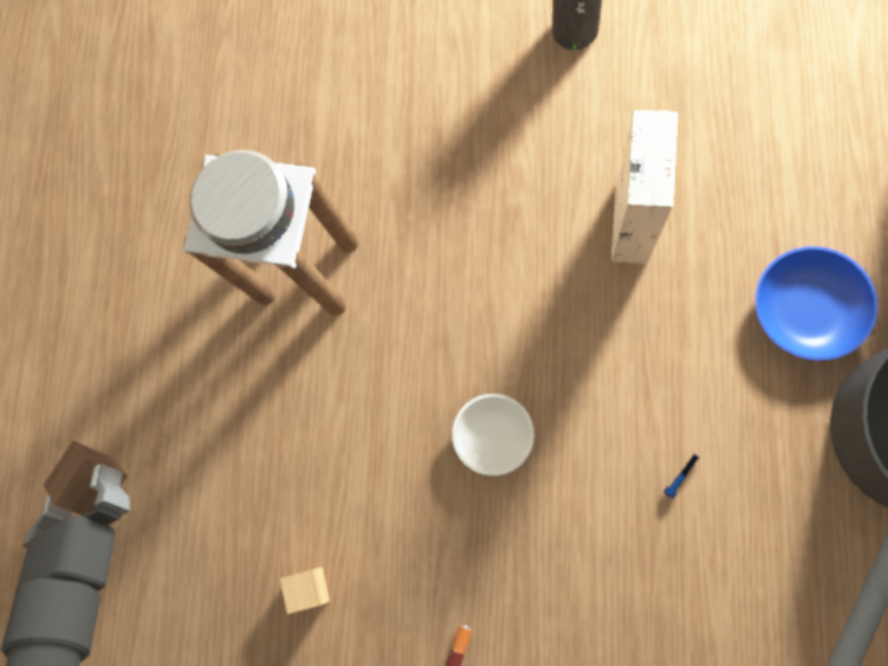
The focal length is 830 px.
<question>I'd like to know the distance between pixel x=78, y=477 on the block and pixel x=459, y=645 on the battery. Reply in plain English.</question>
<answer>Straight-line distance, pixel x=78, y=477 on the block to pixel x=459, y=645 on the battery: 396 millimeters.</answer>
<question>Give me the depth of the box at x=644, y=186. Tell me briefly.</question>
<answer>The scene depth at the box at x=644, y=186 is 712 millimeters.</answer>
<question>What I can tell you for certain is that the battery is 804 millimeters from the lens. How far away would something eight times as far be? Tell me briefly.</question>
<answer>It works out to 6432 millimeters.</answer>
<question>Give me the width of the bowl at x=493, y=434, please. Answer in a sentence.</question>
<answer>The width across the bowl at x=493, y=434 works out to 81 millimeters.</answer>
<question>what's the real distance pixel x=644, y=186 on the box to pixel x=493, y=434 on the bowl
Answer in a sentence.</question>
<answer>Measured point to point, pixel x=644, y=186 on the box and pixel x=493, y=434 on the bowl are 296 millimeters apart.</answer>
